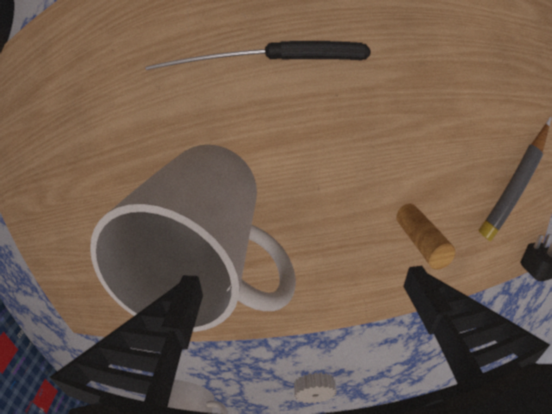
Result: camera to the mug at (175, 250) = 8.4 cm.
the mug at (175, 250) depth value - 8.4 cm
